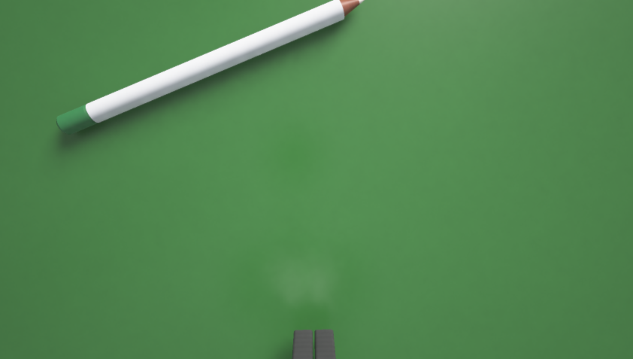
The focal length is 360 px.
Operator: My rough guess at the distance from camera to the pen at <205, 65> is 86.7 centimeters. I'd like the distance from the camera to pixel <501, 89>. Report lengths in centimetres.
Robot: 15.2
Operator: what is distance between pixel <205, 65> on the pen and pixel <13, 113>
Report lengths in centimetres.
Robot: 7.8
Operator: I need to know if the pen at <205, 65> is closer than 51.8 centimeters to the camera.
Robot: yes
